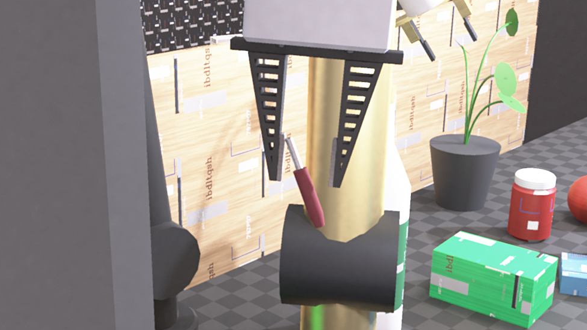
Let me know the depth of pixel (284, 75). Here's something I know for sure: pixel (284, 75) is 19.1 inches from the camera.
19.1 inches, going by the figure you gave.

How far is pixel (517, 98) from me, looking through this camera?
The camera is 104.5 inches from pixel (517, 98).

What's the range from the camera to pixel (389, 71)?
33.7 inches.

